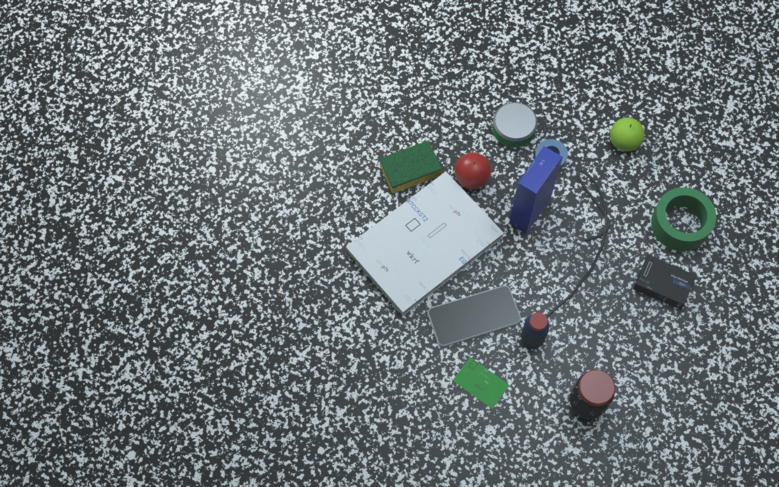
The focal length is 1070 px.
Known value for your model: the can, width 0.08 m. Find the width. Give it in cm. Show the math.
Physical size ~ 8.0 cm (as stated)
So the width is 8.0 cm.
